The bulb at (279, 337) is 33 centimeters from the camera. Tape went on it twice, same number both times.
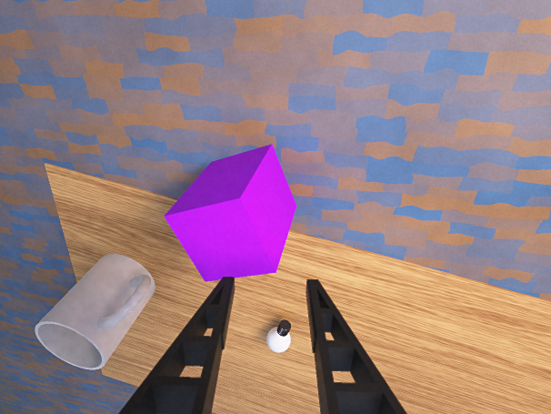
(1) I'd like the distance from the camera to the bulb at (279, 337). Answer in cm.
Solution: 33 centimetres
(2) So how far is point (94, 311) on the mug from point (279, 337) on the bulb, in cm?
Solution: about 17.3 centimetres
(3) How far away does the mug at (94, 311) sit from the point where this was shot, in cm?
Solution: about 29.1 centimetres
